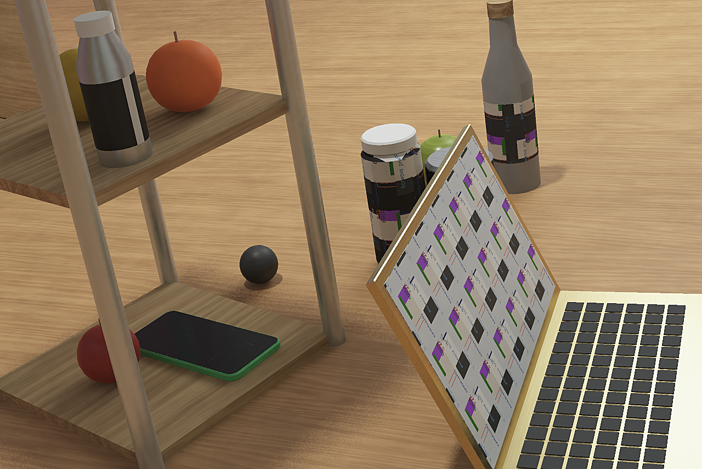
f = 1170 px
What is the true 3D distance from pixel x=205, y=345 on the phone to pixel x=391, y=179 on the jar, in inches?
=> 10.2
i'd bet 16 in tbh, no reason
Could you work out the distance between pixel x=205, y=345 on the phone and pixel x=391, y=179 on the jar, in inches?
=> 10.2
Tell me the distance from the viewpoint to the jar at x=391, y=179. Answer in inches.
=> 48.4
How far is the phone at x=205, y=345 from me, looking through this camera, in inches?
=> 45.4
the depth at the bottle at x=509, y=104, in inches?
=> 54.1
